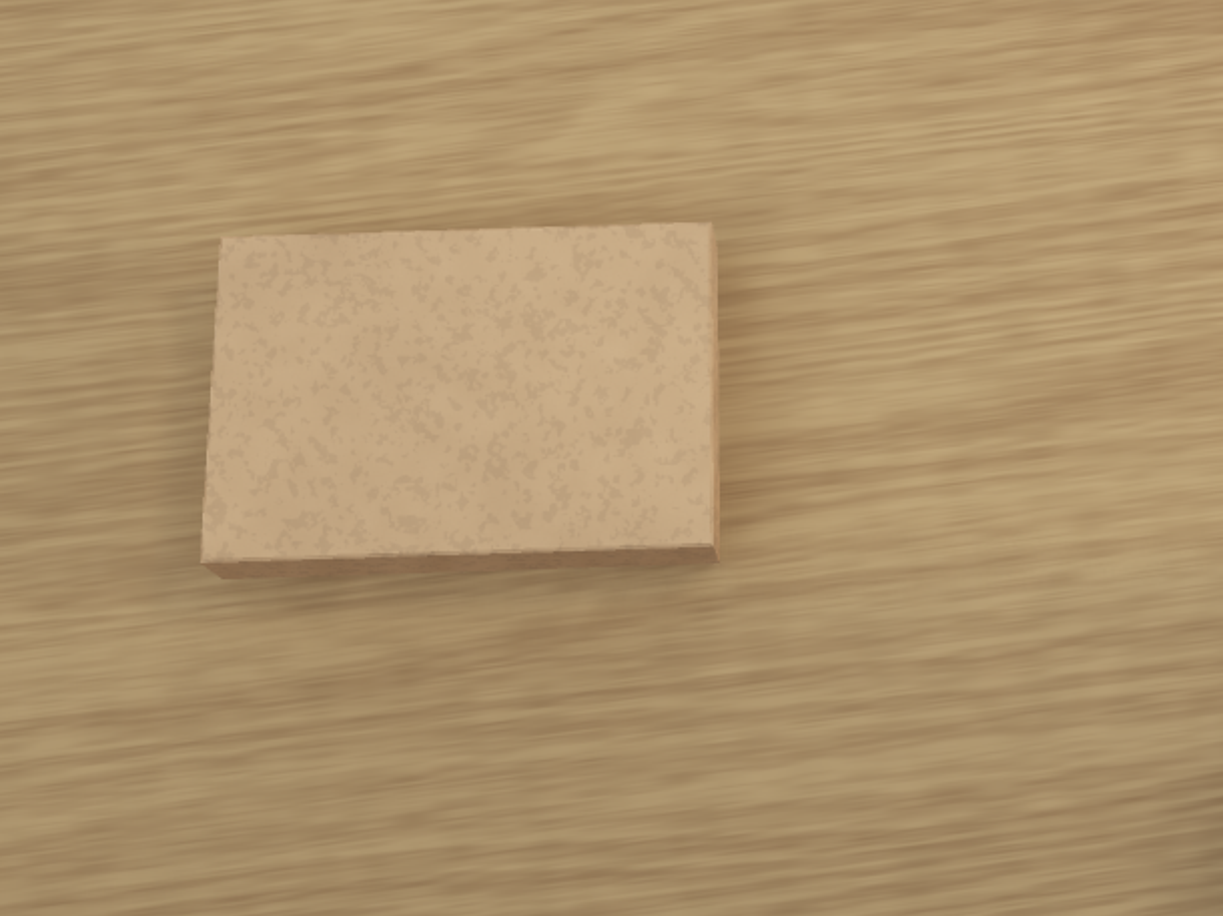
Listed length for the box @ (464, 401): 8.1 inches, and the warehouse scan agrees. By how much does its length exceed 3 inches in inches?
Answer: 5.1 inches
